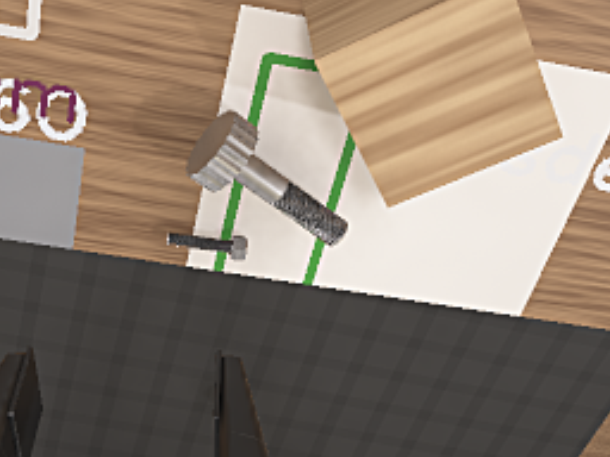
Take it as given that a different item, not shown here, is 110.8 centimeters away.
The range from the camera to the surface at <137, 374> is 32.6 centimeters.
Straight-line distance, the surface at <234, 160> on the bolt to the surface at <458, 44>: 7.5 centimeters.
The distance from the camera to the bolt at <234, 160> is 24.7 centimeters.
